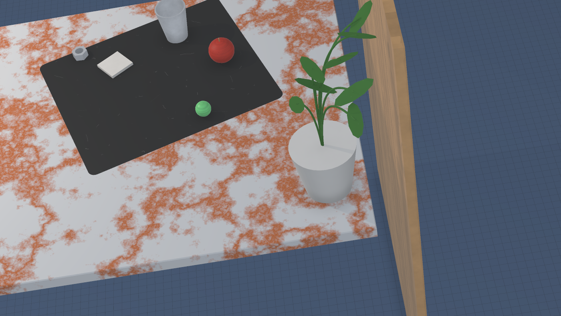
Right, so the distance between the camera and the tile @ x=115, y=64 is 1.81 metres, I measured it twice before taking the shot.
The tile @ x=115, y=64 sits 1.81 metres from the camera.
